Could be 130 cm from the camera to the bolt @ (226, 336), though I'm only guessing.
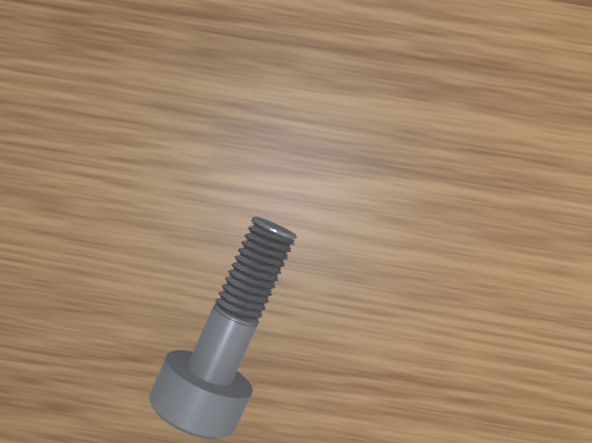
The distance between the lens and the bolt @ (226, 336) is 20 cm.
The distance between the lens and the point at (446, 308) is 22 cm.
